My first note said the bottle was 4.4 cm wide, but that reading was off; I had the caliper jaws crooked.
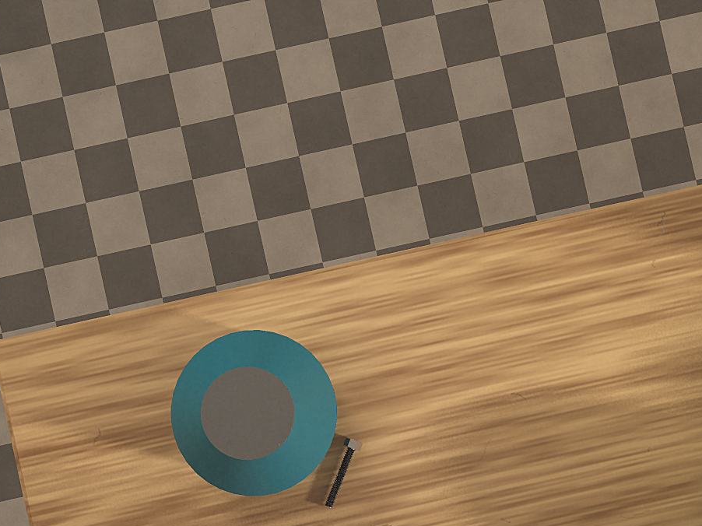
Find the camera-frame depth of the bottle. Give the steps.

Physical size ≈ 5.7 cm
Edges: (175, 386), (331, 439)
Size in the image = √((331 − 175)² + (439 − 386)²) = 165 px
Focal length ≈ 1820 px
Distance from the camera = focal length × physical size / size in the image = 1820 × 5.7 / 165 = 62.9 cm
